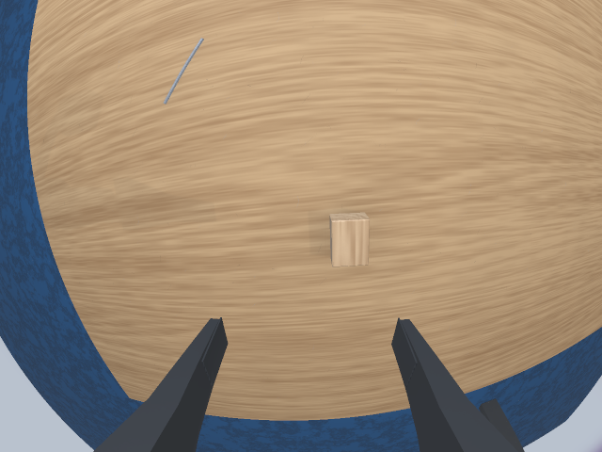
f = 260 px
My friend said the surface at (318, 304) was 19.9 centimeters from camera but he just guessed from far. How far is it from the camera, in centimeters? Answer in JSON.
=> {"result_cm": 27.1}
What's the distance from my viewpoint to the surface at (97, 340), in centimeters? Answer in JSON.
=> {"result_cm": 31.8}
